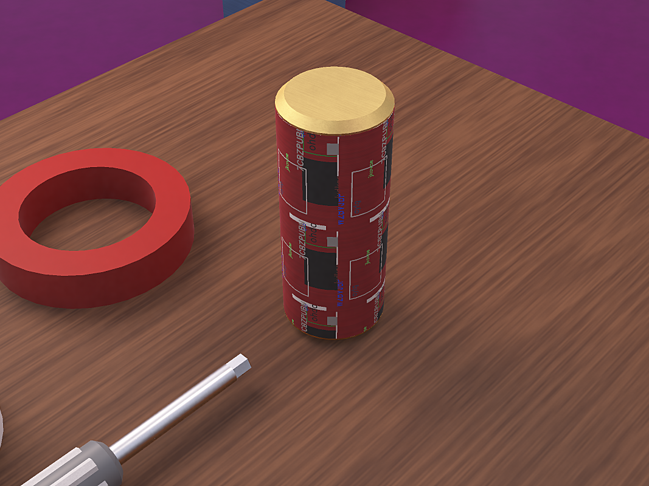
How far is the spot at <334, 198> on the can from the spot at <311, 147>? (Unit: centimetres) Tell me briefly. I get 2.8cm.
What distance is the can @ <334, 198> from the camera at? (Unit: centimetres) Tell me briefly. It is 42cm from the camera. It's 42cm.
